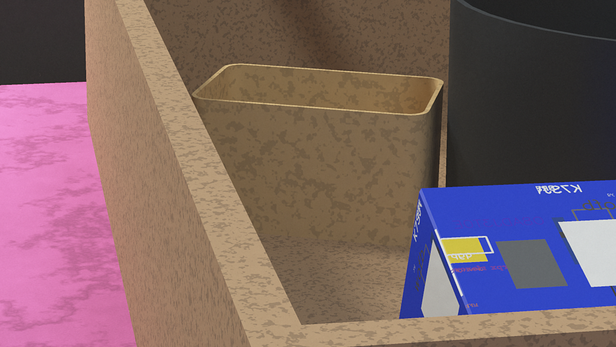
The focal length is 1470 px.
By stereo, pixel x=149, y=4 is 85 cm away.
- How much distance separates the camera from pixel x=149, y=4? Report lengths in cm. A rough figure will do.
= 85
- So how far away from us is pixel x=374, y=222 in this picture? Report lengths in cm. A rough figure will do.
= 67
